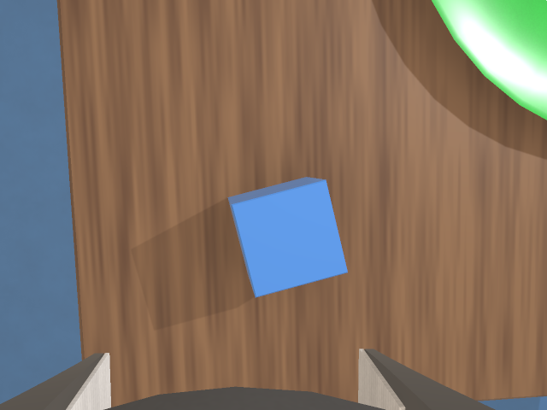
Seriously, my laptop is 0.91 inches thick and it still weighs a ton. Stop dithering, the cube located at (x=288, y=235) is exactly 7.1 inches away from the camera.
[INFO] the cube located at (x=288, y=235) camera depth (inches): 7.1
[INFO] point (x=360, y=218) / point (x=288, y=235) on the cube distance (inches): 2.2
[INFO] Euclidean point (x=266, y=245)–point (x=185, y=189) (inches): 2.2
